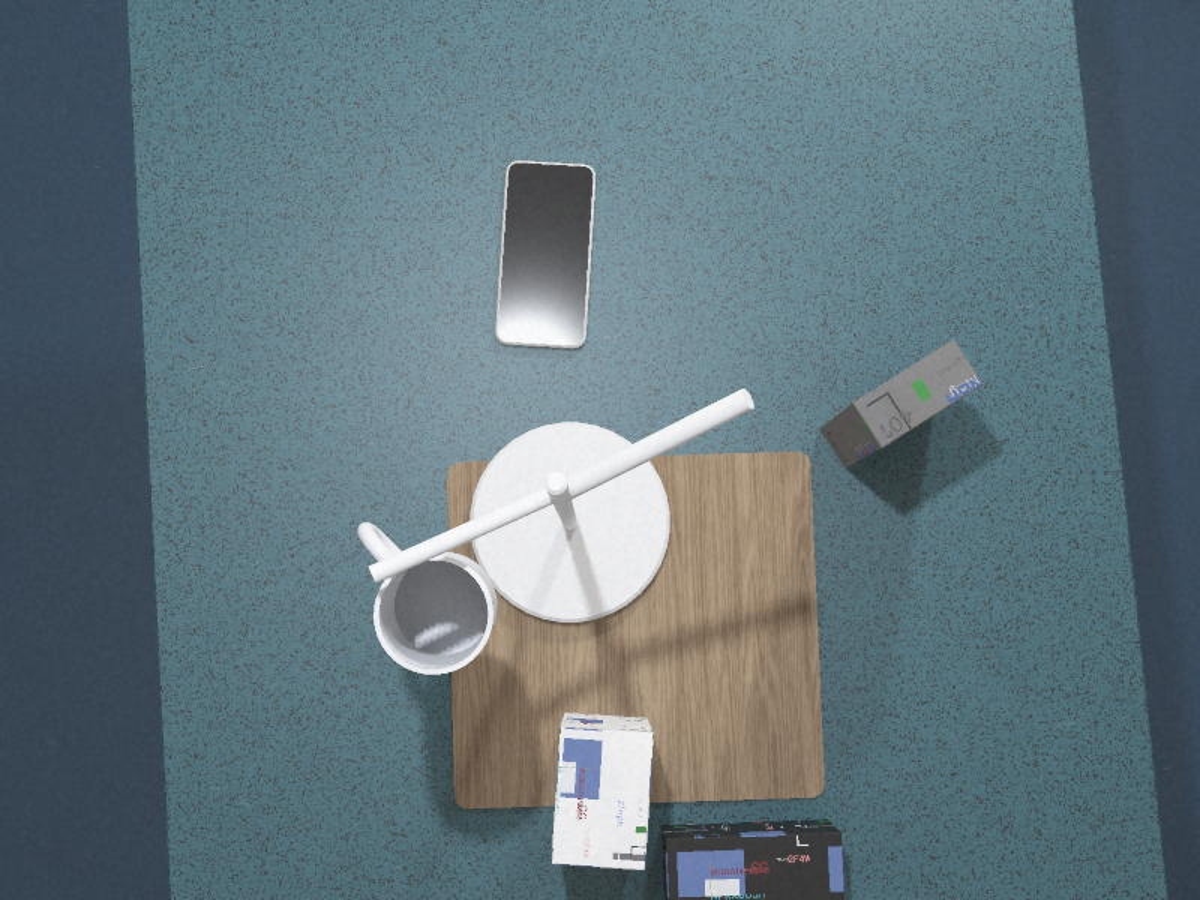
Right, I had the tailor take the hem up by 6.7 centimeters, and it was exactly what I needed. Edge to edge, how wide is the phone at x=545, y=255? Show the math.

Depth ≈ 131.1 cm
Endpoints: (501, 252), (590, 257)
Size in pixels = √((590 − 501)² + (257 − 252)²) = 89 px
Focal length ≈ 1610 px
Actual size = depth × size in pixels / focal length = 131.1 × 89 / 1610 = 7.2 cm
